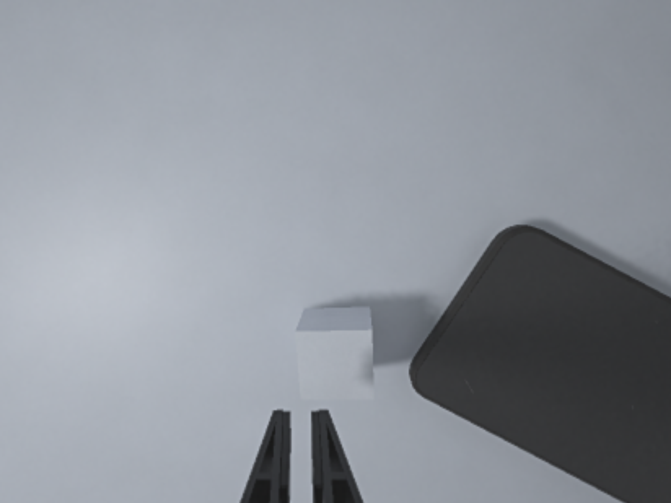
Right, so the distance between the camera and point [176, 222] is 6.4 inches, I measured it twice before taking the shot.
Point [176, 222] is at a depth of 6.4 inches.
